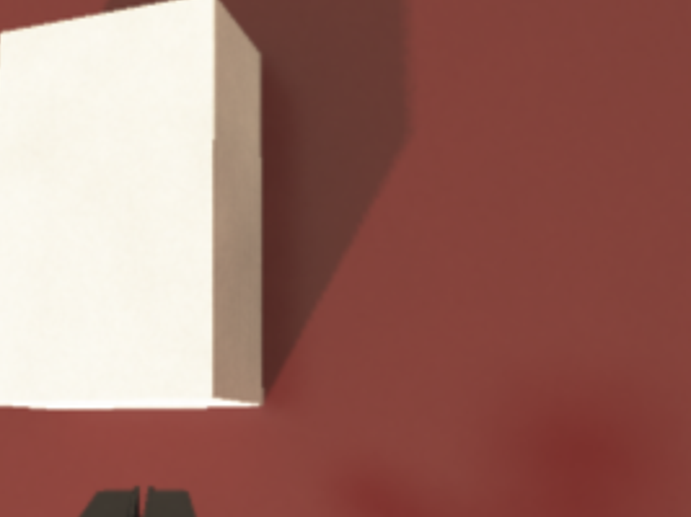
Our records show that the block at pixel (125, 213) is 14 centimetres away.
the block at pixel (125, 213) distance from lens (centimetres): 14
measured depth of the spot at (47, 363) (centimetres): 14
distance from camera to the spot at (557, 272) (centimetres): 15
